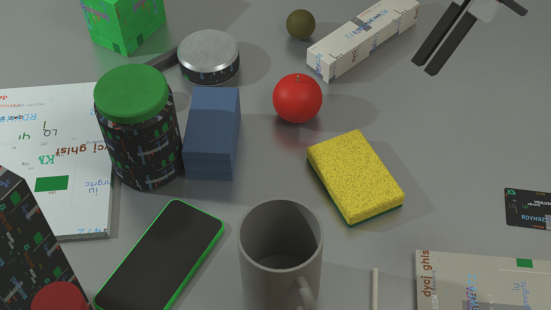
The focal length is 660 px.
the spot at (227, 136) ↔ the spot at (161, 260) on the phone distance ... 16.2 centimetres.
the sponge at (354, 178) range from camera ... 78.7 centimetres.
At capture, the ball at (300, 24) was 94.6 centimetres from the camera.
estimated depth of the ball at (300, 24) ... 94.6 centimetres.
